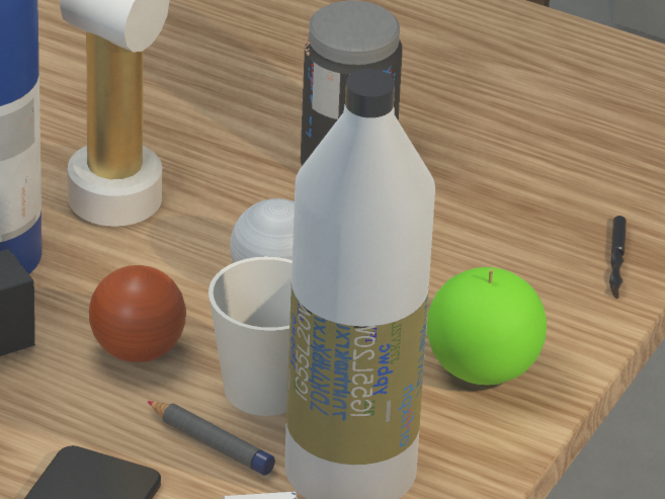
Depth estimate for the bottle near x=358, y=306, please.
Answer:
Approximately 2.29 m.
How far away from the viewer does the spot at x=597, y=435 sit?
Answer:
Approximately 3.8 m.
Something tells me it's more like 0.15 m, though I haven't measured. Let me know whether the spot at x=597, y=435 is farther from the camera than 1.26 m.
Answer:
Yes.
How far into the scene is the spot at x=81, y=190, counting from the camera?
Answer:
Approximately 2.61 m.
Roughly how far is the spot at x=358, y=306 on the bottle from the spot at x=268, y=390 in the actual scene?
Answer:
Approximately 0.18 m.
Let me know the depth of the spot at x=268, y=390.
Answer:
Approximately 2.45 m.
